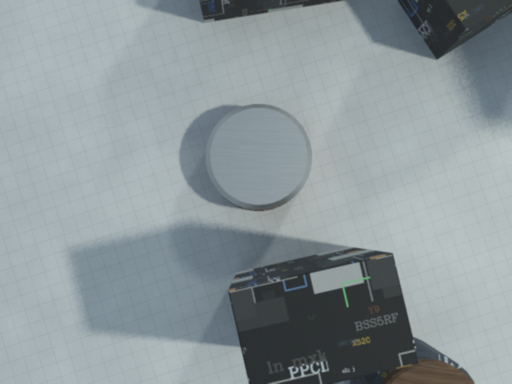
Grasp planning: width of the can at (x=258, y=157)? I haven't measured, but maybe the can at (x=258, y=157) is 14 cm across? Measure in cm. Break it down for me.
Distance from the camera ≈ 50.8 cm
Edge pixels: (206, 157), (311, 157)
Apparent span = 311 - 206 = 105 px
Focal length ≈ 640 px
Real span = distance from the camera * apparent span / focal length = 50.8 * 105 / 640 = 8.3 cm
